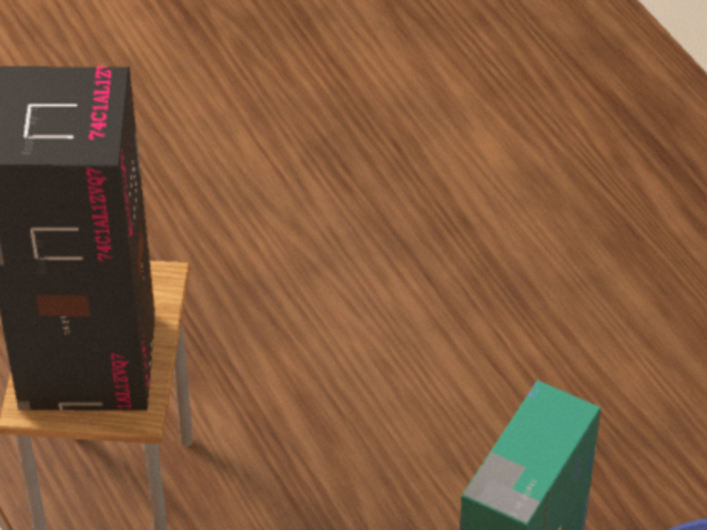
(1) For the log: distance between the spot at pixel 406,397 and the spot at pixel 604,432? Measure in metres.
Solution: 0.13
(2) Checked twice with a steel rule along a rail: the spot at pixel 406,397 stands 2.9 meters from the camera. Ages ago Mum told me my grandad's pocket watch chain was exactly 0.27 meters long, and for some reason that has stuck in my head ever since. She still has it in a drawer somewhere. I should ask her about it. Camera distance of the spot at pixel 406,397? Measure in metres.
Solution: 2.9
